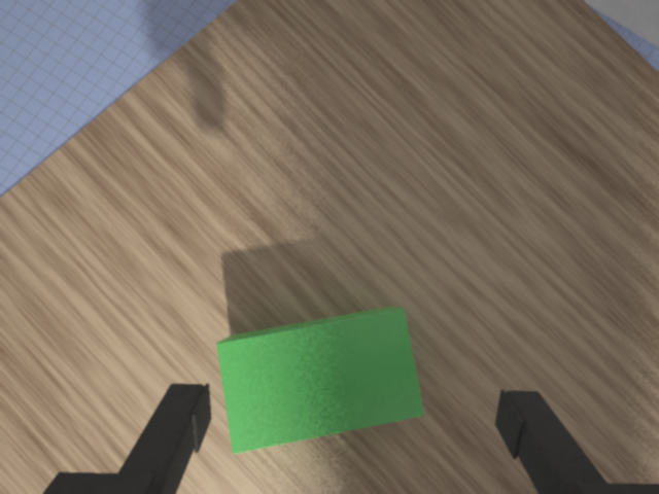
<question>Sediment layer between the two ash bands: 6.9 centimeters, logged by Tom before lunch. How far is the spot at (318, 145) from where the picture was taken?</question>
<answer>Roughly 24.6 centimeters.</answer>
